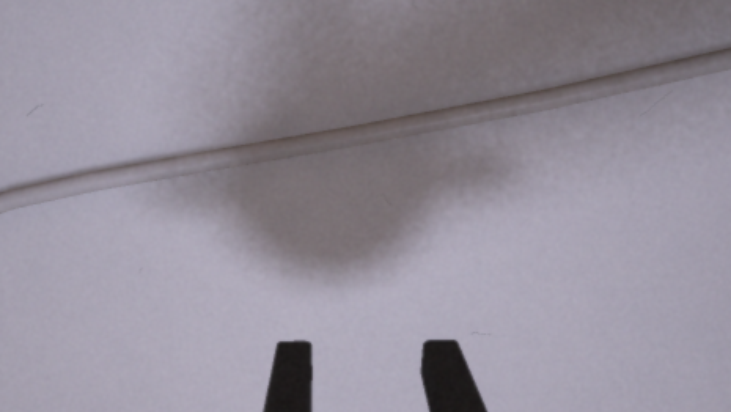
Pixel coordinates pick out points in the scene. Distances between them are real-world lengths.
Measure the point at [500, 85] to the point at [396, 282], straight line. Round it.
It's about 0.08 m.
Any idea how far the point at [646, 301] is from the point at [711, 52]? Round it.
Roughly 0.09 m in a straight line.
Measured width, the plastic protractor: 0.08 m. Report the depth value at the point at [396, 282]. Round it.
Around 0.22 m.
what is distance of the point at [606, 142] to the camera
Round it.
The camera is 0.2 m from the point at [606, 142].
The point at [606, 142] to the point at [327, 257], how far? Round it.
Roughly 0.1 m in a straight line.
